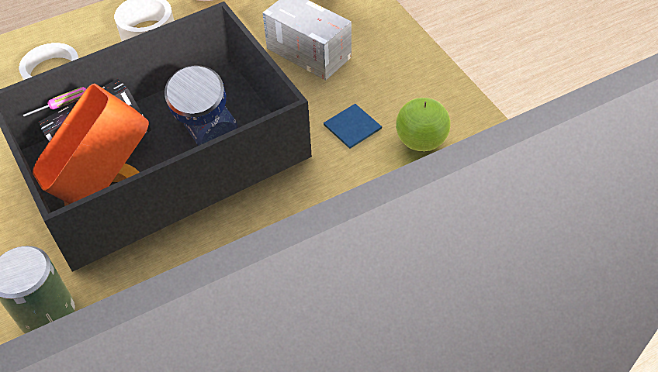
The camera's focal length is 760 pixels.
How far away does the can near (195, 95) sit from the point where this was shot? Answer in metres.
1.088 m
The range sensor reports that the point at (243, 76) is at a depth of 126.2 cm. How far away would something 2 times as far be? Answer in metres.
2.524 m
